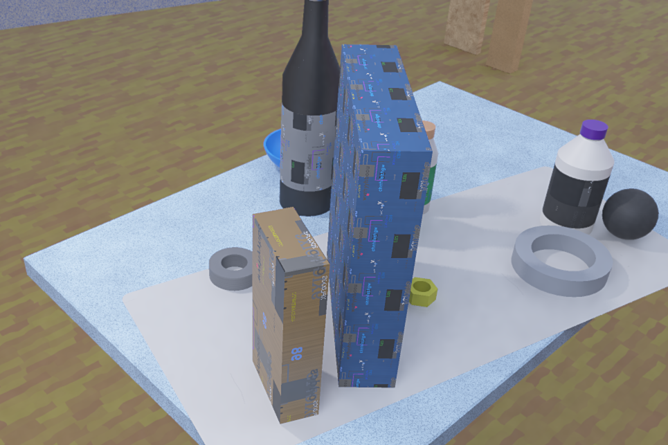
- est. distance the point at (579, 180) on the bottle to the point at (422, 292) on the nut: 0.261 meters.
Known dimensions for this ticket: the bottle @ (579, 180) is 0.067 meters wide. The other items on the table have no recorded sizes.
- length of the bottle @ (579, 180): 0.141 meters.
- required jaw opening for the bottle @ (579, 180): 0.067 meters.
